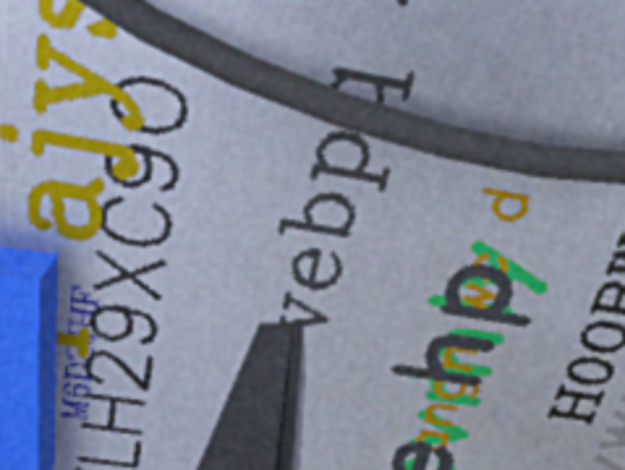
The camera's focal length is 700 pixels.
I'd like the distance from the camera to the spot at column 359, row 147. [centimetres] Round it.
14 cm.
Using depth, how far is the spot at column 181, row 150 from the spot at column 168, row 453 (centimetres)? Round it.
8 cm.
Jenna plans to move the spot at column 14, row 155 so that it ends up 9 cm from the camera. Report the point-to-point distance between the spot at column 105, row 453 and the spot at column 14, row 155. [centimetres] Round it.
8 cm.
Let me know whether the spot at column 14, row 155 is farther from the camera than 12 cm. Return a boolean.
True
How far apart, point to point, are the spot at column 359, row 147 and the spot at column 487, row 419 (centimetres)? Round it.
8 cm.
